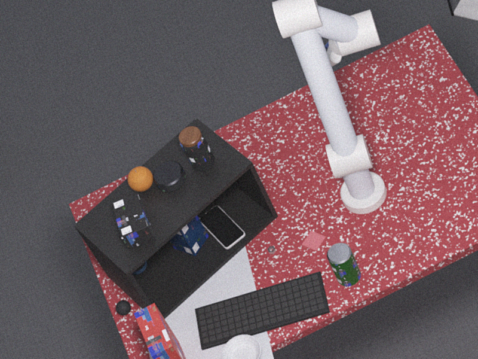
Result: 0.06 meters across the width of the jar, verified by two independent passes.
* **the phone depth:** 4.3 meters
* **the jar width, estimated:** 0.06 meters
